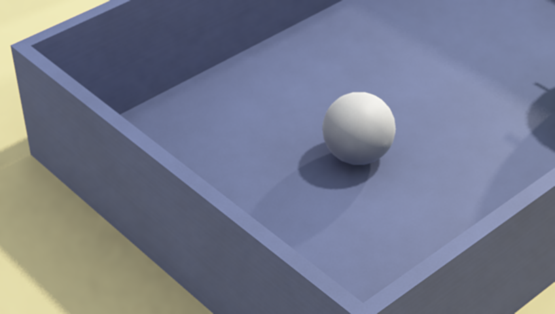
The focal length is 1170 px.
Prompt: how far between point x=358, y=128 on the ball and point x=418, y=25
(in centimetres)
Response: The distance is about 16 cm.

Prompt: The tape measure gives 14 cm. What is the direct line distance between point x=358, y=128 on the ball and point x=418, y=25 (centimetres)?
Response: It comes to 14 cm.

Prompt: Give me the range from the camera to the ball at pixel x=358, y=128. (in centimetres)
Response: Depth: 56 cm.

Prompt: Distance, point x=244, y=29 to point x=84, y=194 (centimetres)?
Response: Straight line: 14 cm.

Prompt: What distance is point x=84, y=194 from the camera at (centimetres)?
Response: The camera is 56 cm from point x=84, y=194.

